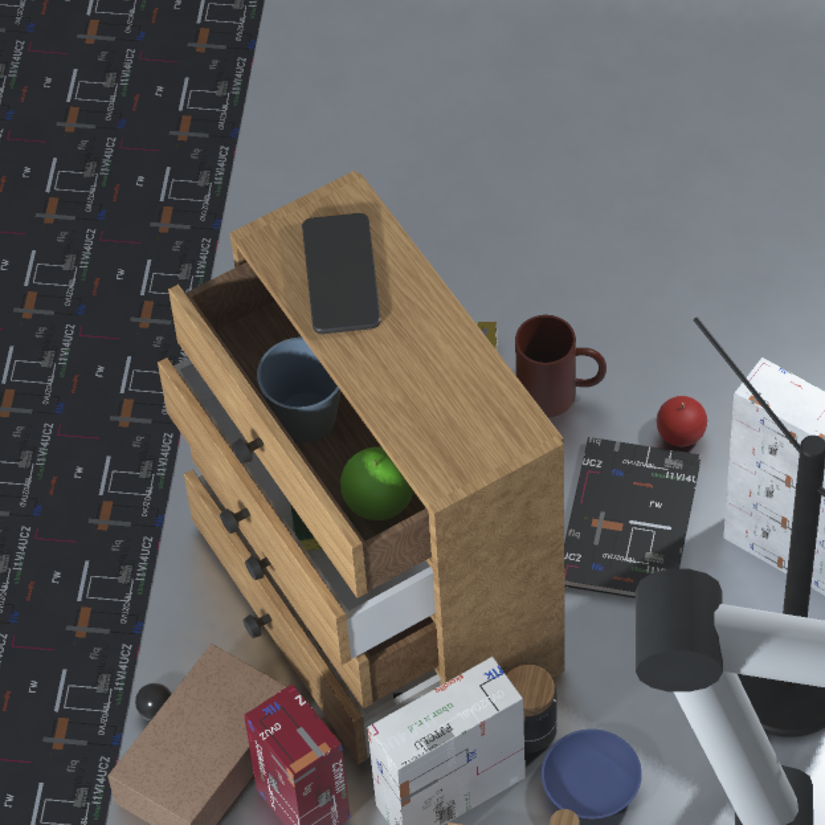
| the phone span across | 0.07 metres. |
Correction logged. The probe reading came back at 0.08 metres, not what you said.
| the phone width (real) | 0.08 metres. |
